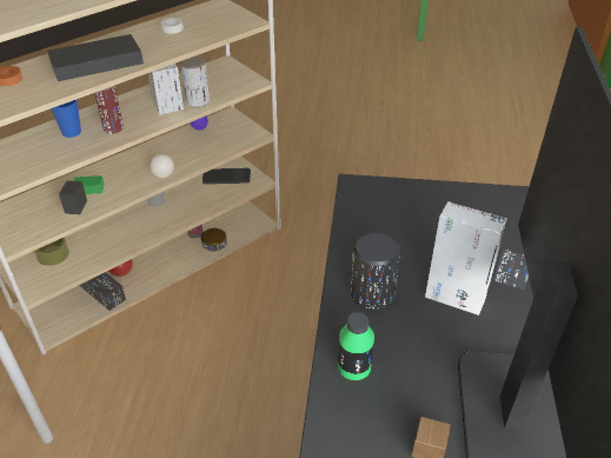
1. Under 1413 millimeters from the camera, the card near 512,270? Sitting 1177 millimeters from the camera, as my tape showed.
yes
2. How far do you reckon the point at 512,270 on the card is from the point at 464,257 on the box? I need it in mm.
~182 millimeters
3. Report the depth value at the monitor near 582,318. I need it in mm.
~736 millimeters
